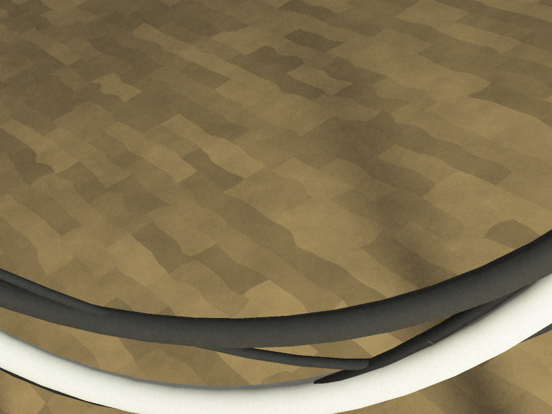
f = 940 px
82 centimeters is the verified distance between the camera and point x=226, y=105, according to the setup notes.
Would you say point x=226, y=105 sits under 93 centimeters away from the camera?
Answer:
yes
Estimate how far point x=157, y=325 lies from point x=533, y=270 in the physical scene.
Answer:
roughly 9.8 centimeters
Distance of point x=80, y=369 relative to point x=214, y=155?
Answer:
roughly 49.4 centimeters
